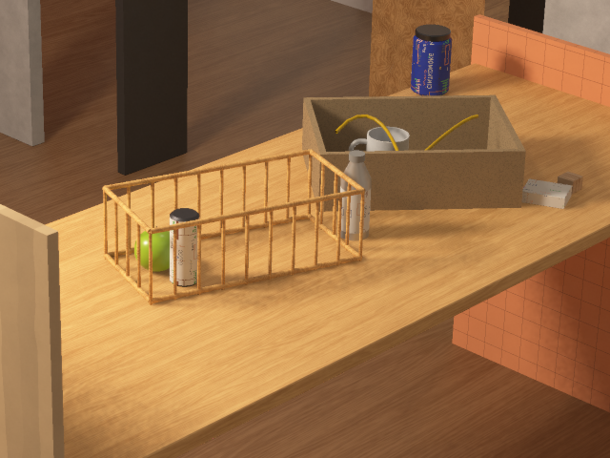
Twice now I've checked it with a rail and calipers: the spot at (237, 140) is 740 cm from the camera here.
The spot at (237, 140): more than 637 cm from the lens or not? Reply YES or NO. YES
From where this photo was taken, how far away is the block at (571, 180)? The distance between the lens and the block at (571, 180) is 476 cm.
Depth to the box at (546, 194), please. The distance from the camera to the box at (546, 194) is 470 cm.
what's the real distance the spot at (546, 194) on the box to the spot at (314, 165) In the real scene, the spot at (546, 194) on the box and the spot at (314, 165) are separated by 56 cm, point to point.
